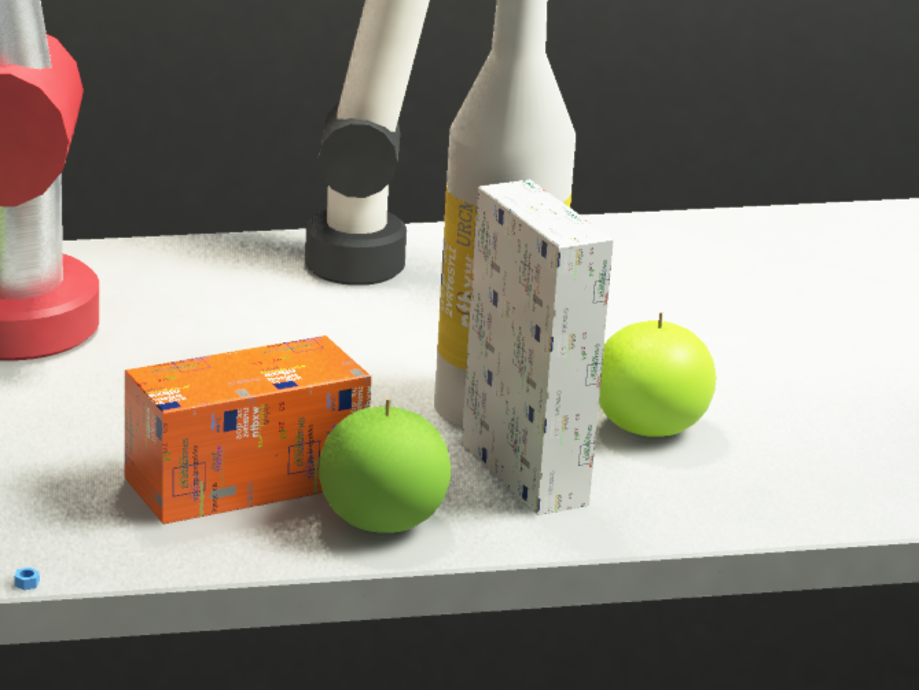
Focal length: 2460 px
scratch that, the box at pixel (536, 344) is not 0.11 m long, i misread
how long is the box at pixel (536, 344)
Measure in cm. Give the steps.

Depth ≈ 144.5 cm
Edges: (527, 504), (547, 193)
Size in the image = √((547 − 527)² + (504 − 193)²) = 312 px
Actual size = depth × size in the image ÷ focal length = 144.5 × 312 ÷ 2460 = 18.3 cm
